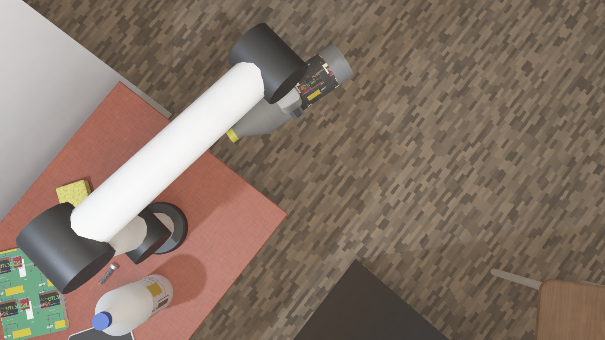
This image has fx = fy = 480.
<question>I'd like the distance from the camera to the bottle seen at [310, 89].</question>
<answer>1.054 metres</answer>
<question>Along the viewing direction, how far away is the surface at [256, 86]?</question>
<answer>0.794 metres</answer>
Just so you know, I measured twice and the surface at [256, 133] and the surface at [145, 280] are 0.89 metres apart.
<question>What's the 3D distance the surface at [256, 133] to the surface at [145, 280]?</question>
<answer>0.89 metres</answer>
